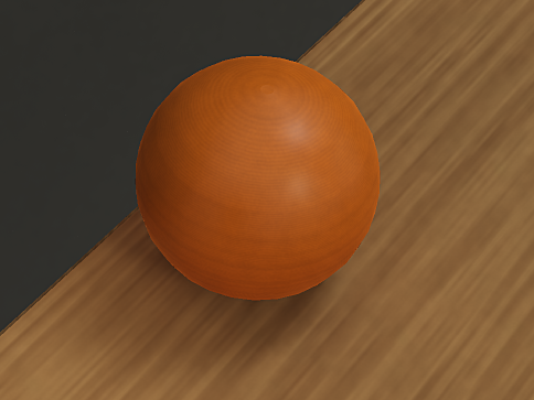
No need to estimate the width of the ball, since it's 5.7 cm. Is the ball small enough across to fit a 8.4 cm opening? Yes.
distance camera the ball Approximately 31 cm.
